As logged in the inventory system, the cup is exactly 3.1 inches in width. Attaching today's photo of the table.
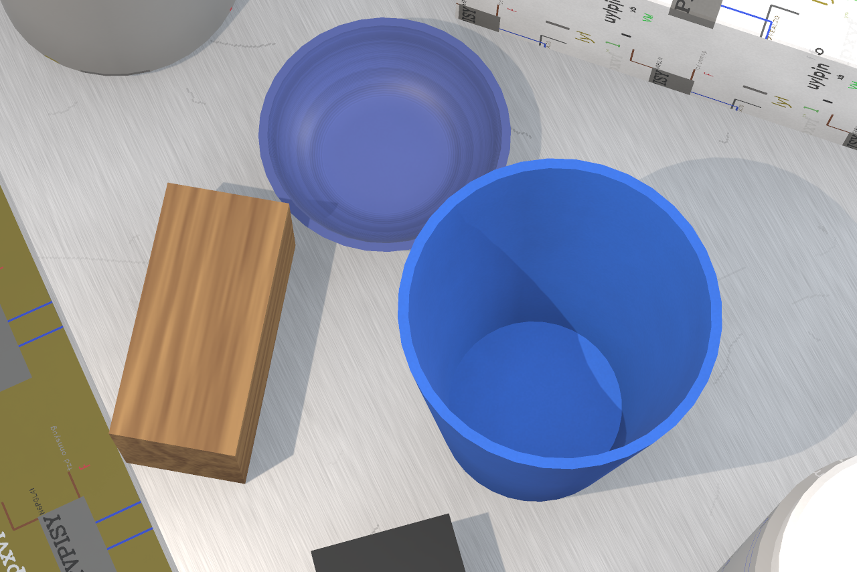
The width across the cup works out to 3.1 inches.
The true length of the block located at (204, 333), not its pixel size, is 3.2 inches.
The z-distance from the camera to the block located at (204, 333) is 21.1 inches.
